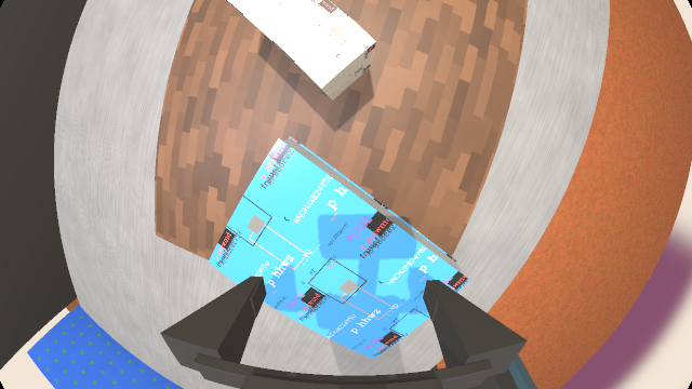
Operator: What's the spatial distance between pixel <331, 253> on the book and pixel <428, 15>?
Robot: Straight-line distance, pixel <331, 253> on the book to pixel <428, 15>: 22.5 cm.
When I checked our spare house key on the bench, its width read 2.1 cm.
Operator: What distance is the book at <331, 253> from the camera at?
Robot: The distance between the lens and the book at <331, 253> is 19.6 cm.
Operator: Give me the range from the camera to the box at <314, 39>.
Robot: The camera is separated from the box at <314, 39> by 11.9 cm.
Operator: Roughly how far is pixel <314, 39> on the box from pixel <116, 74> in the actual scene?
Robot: Pixel <314, 39> on the box and pixel <116, 74> are 28.9 cm apart.
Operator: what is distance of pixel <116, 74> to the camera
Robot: The camera sees pixel <116, 74> at a depth of 18.5 cm.
